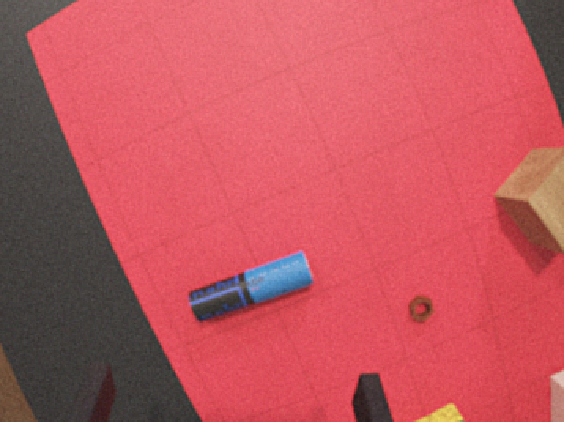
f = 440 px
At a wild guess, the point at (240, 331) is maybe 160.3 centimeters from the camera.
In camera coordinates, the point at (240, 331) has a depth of 24 centimeters.
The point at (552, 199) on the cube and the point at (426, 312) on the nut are 9.4 centimeters apart.
